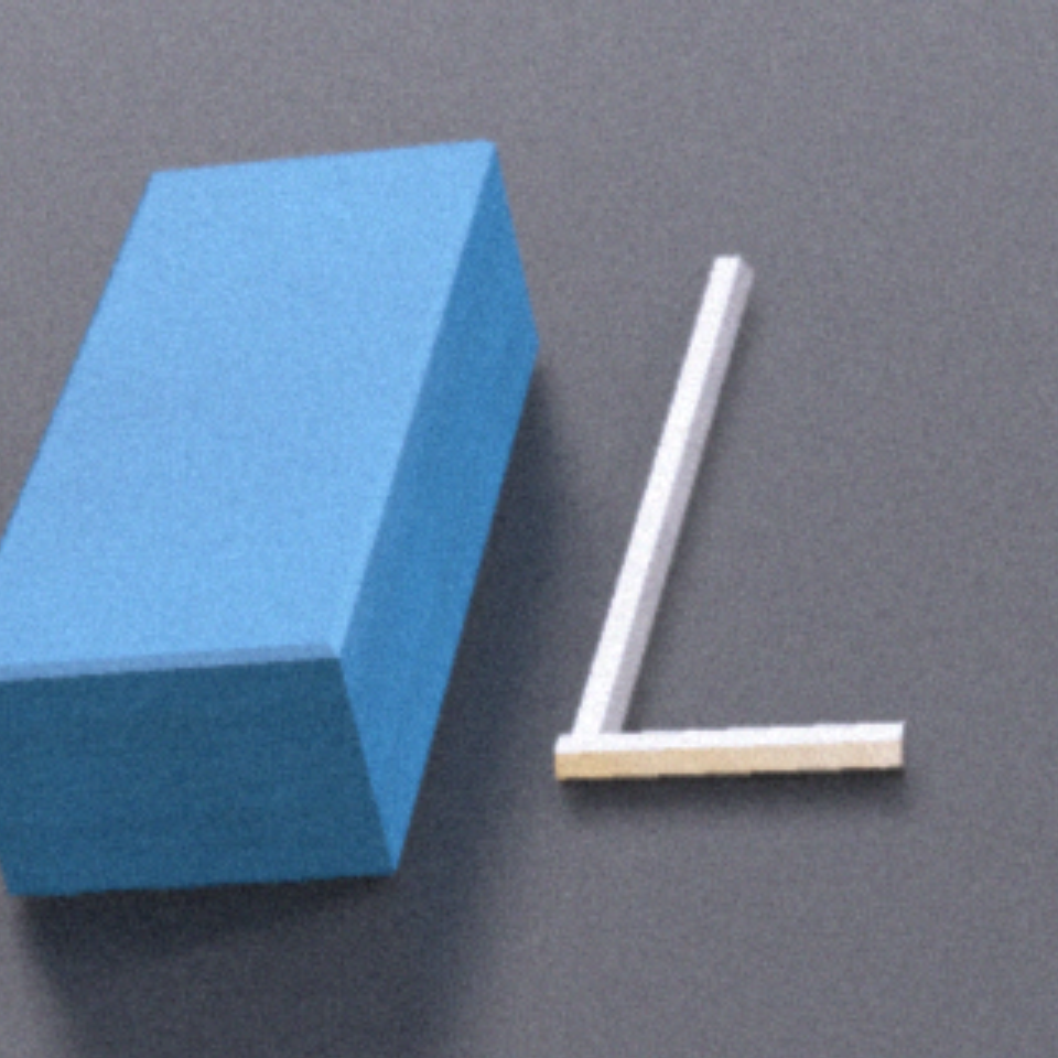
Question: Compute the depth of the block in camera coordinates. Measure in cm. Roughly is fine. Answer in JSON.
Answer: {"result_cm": 40}

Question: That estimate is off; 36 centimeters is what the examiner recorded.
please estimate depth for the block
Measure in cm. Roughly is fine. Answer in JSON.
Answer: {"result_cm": 36}

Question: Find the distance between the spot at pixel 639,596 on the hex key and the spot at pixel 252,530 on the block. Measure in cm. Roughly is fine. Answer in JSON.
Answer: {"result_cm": 3}

